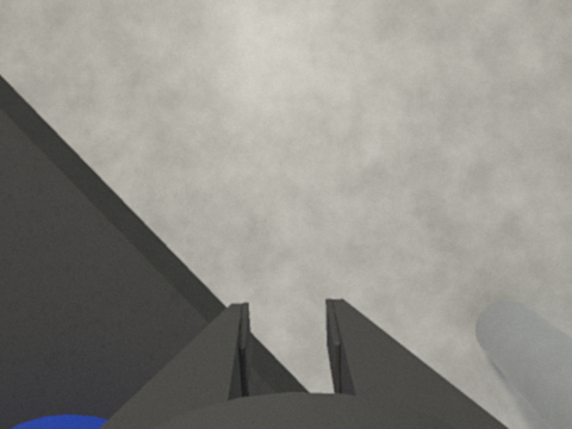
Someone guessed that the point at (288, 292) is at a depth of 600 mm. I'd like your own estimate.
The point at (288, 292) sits 893 mm from the camera.
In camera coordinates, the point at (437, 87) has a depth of 854 mm.
